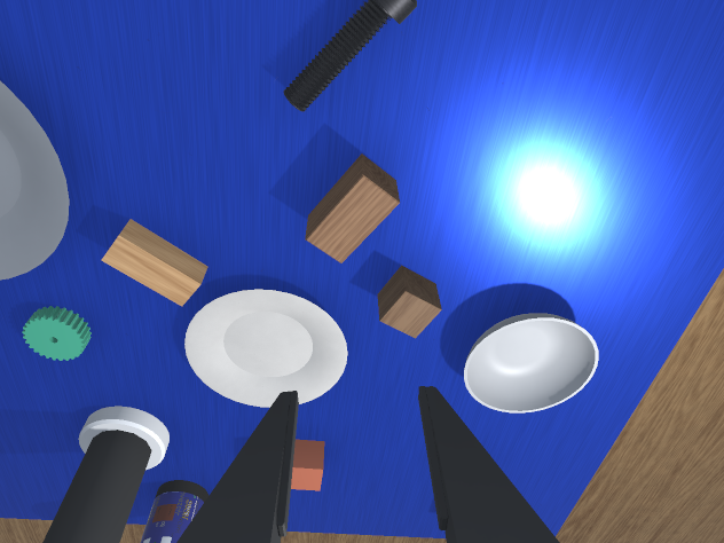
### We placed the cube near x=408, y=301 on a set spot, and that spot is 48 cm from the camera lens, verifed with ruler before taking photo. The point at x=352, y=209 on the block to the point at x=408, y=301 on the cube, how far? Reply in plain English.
I get 11 cm.

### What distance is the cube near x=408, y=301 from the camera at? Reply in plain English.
The answer is 48 cm.

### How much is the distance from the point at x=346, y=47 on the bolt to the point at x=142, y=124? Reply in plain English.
I get 18 cm.

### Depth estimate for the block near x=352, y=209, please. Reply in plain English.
The camera is 42.2 cm from the block near x=352, y=209.

